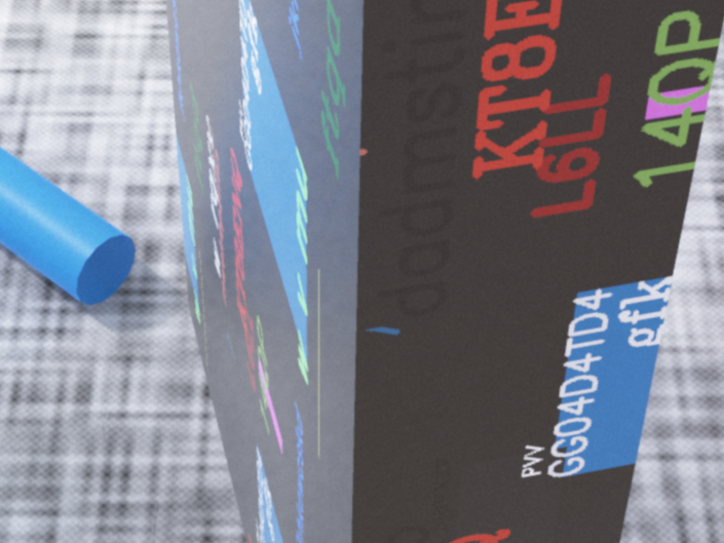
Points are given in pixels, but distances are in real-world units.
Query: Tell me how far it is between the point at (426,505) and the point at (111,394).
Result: 24.9 centimeters.
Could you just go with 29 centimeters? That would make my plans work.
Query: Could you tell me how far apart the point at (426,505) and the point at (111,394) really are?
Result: 24.9 centimeters.
